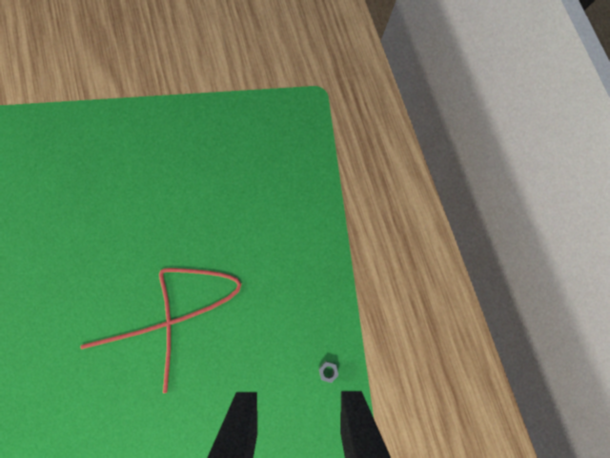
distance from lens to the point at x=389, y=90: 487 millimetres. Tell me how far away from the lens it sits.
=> 487 millimetres.
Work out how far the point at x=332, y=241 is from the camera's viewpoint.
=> 437 millimetres.
